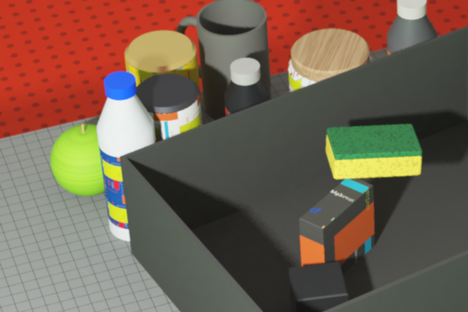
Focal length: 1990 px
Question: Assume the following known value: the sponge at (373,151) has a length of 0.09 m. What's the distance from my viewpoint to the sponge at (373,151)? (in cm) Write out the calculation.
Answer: Real size = 9.0 cm (as stated)
Opposite edges: (327, 153), (421, 149)
Apparent size = sqrt((421 - 327)**2 + (153 - 149)**2) = 94 px
Distance = focal length * real size / apparent size = 1990 * 9.0 / 94 = 190.5 cm
